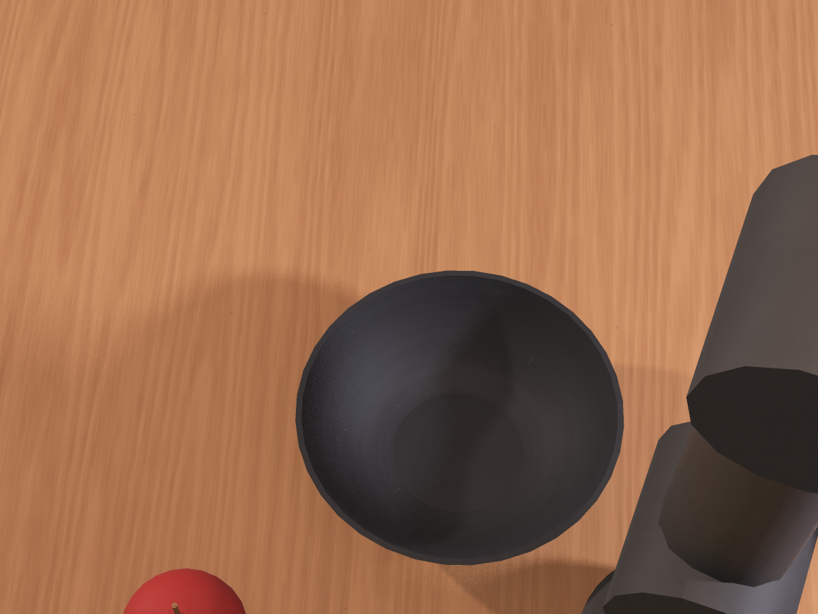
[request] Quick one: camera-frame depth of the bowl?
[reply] The depth is 89 cm.
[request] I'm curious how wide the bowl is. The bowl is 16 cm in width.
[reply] 16 cm wide.
